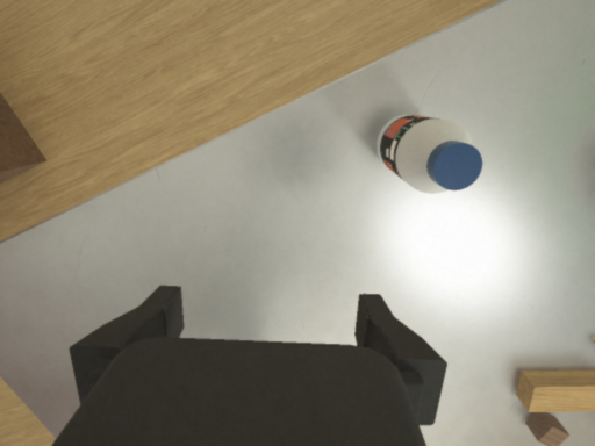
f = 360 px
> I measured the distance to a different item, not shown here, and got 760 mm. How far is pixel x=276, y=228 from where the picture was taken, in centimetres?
36.3 cm
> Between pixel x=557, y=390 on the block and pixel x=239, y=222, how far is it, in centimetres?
39.6 cm
